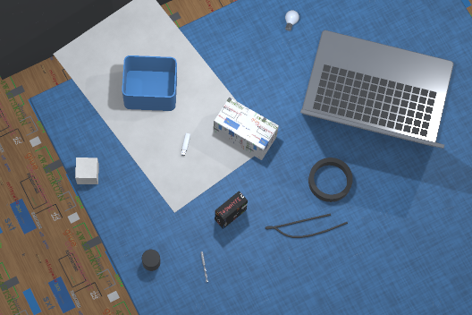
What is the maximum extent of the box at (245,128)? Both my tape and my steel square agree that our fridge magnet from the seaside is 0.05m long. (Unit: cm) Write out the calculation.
Distance from the camera: about 280.2 cm
Edge pixels: (219, 113), (271, 143)
Size in the image = sqrt((271 - 219)^2 + (143 - 113)^2) = 60 px
Focal length: about 1270 px
Real size = distance from the camera * size in the image / focal length = 280.2 * 60 / 1270 = 13.2 cm
